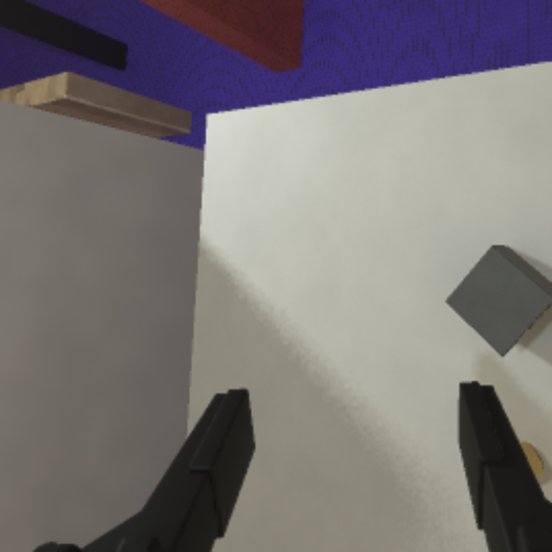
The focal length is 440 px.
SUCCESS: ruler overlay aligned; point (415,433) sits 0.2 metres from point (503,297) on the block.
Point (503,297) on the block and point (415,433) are 0.2 metres apart.
